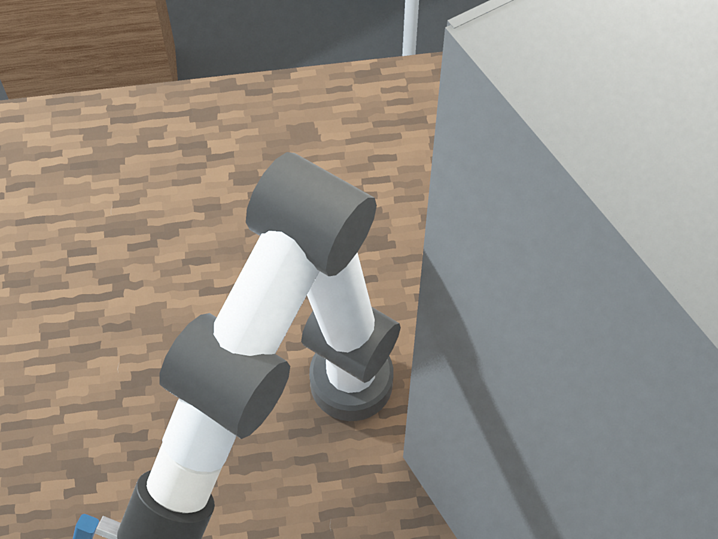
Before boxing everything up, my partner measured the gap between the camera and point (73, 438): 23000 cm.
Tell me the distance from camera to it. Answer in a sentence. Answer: It looks closer to 116.6 cm, so I'd double-check that 23000 cm.
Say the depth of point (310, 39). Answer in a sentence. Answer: That's 262.4 cm.
